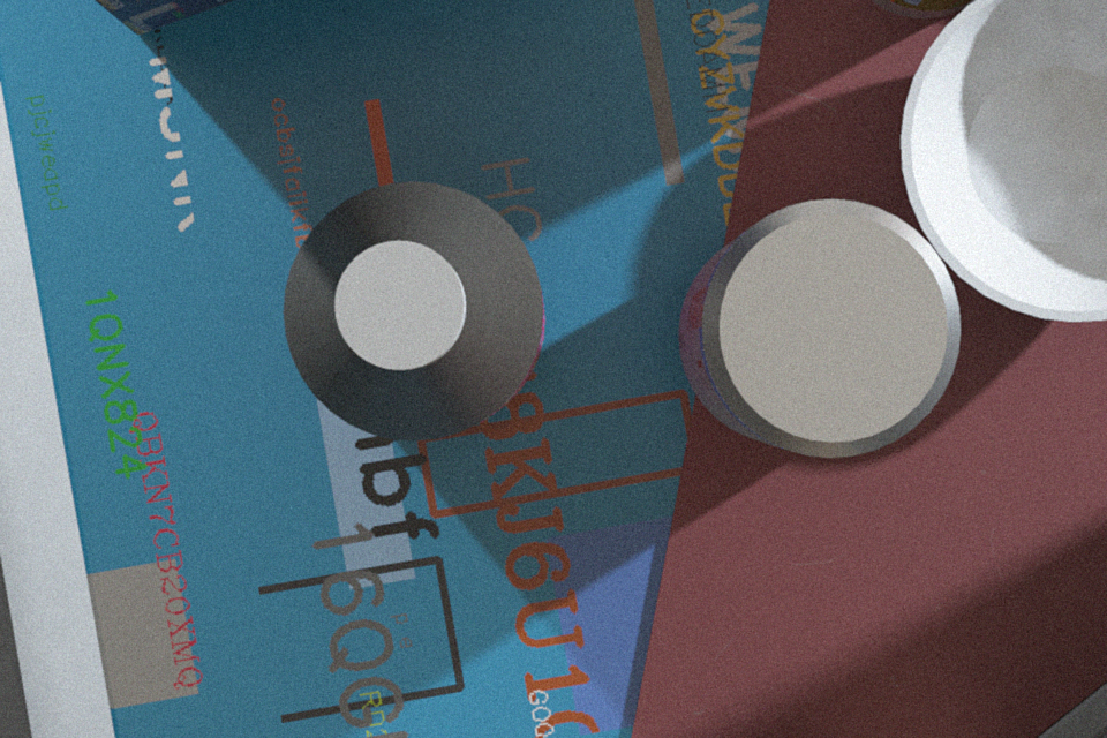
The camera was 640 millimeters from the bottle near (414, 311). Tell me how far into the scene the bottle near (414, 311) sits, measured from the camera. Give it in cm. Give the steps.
Depth = 64.0 cm (from the question)
Answer: 64.0 cm
